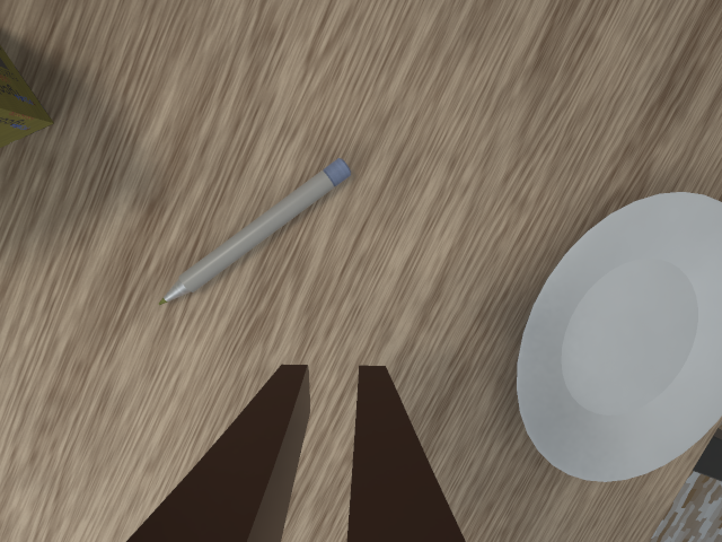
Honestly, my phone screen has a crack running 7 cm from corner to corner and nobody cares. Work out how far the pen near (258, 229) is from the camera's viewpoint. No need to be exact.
about 19 cm

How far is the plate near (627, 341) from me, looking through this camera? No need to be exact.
about 28 cm

